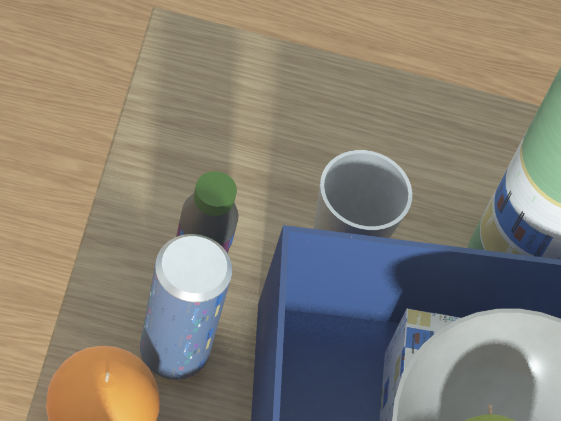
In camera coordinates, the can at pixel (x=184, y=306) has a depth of 42.1 inches.
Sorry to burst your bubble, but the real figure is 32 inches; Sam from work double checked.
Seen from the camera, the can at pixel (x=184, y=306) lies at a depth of 32 inches.
